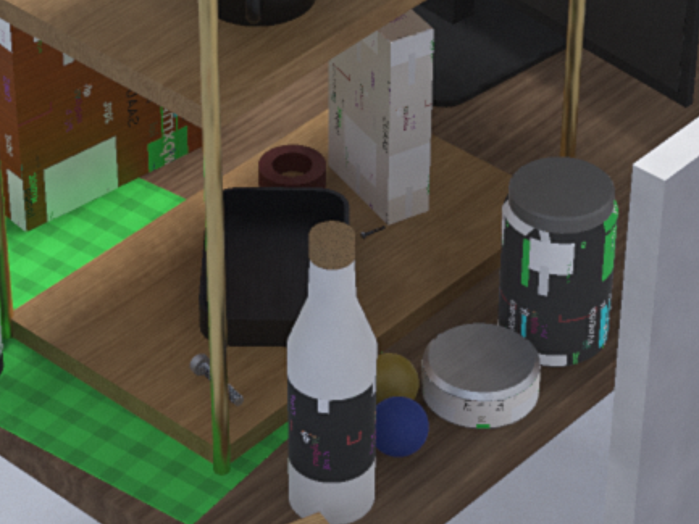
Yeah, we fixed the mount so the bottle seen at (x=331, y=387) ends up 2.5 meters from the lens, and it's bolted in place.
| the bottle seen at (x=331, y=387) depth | 2.5 meters. |
